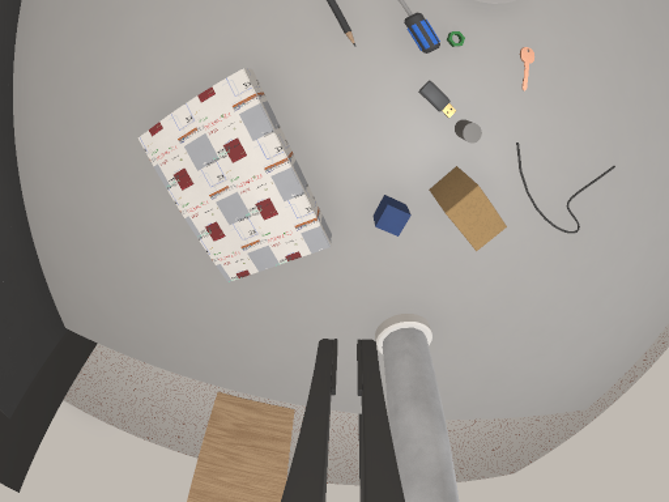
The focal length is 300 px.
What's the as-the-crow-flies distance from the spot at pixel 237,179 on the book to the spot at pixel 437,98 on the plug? 0.226 m
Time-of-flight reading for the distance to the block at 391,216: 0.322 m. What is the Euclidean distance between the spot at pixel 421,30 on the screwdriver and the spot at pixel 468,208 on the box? 0.18 m
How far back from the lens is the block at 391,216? 0.322 m
